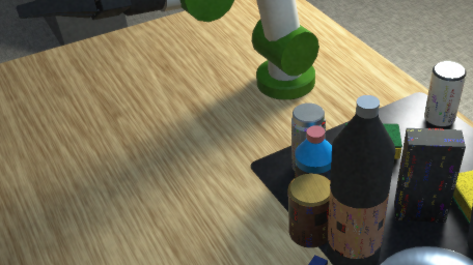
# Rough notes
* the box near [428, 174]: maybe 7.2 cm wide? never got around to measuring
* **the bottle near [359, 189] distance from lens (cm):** 78.3
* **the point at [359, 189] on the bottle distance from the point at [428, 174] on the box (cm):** 18.6
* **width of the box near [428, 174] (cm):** 9.3
